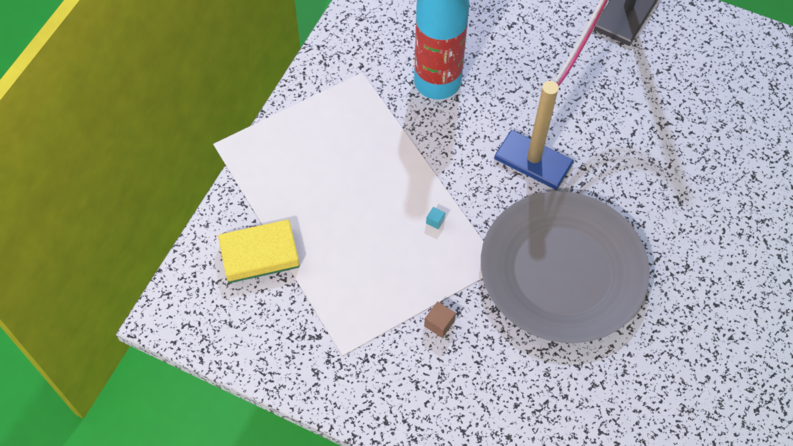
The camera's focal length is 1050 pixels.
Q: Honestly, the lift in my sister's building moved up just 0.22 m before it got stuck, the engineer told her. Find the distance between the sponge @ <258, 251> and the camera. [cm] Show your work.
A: Real size ≈ 7.2 cm
Opposite edges: (253, 227), (264, 275)
Size in pixels = √((264 − 253)² + (275 − 227)²) = 49 px
Depth = focal length × real size ÷ size in pixels = 1050 × 7.2 ÷ 49 = 154.3 cm
